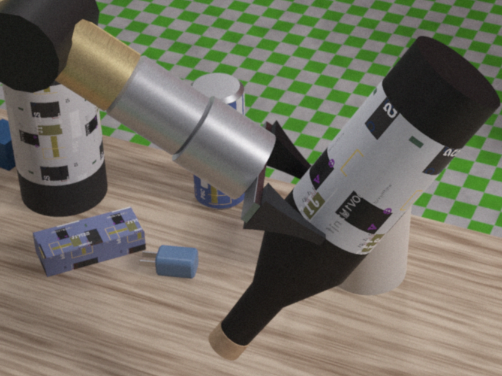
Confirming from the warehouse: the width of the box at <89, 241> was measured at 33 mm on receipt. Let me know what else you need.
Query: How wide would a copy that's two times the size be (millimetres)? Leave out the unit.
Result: 66
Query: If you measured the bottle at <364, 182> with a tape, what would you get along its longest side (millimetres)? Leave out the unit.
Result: 224
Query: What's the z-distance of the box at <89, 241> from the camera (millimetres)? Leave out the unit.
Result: 862
